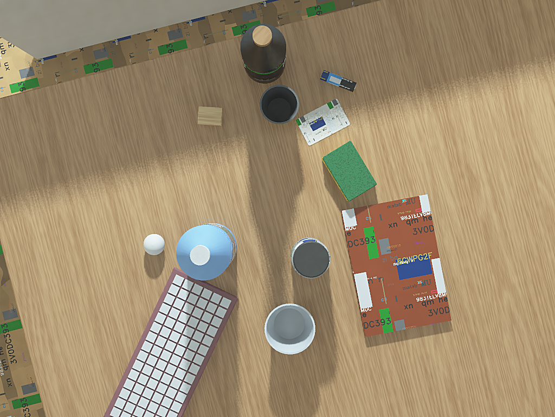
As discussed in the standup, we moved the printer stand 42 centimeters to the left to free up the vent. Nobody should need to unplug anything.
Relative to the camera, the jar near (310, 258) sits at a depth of 172 centimeters.
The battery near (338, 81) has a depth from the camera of 183 centimeters.
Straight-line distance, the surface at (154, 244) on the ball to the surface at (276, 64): 40 centimeters.
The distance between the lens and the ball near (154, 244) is 181 centimeters.
